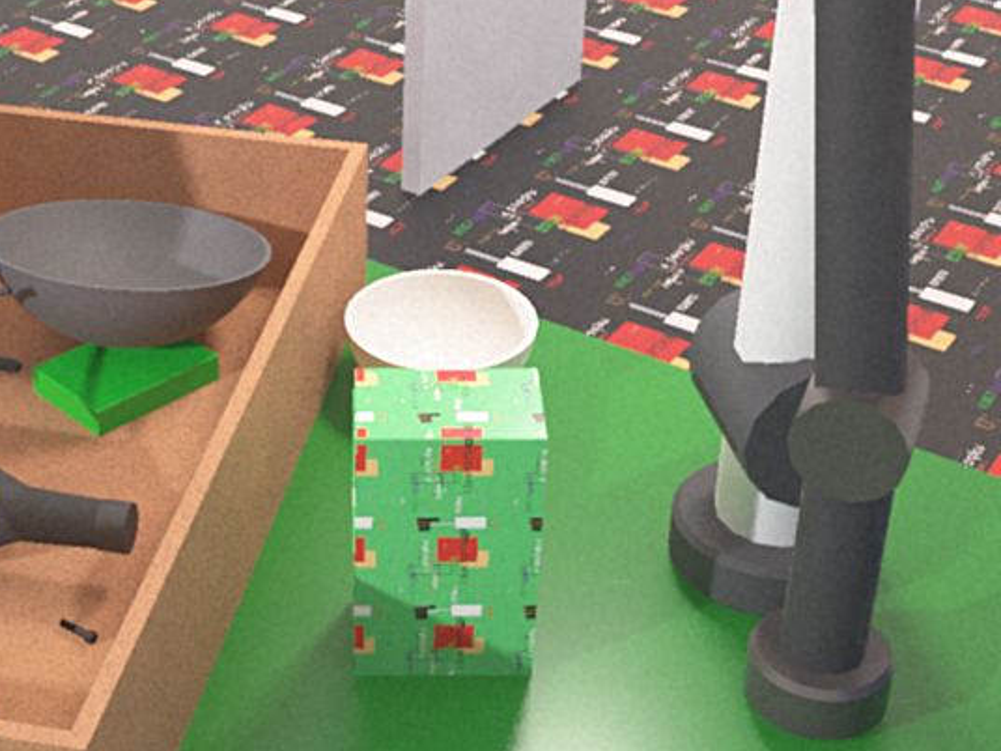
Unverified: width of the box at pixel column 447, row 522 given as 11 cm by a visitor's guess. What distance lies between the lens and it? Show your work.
True size ~ 9.7 cm
Endpoints: (353, 523), (540, 523)
Size in the image = 540 - 353 = 187 px
Focal length ~ 2090 px
Distance from the camera = focal length * true size / size in the image = 2090 * 9.7 / 187 = 108.4 cm
